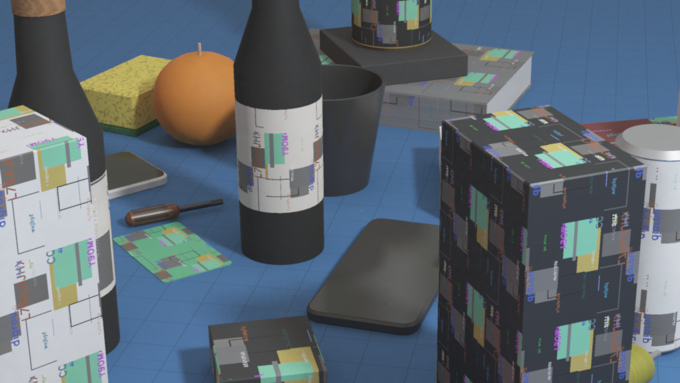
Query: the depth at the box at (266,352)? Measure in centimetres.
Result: Maybe 77.7 cm.
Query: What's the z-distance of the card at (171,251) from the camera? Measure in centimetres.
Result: 96.1 cm.
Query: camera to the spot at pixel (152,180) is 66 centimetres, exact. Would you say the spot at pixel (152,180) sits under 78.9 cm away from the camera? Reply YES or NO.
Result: YES
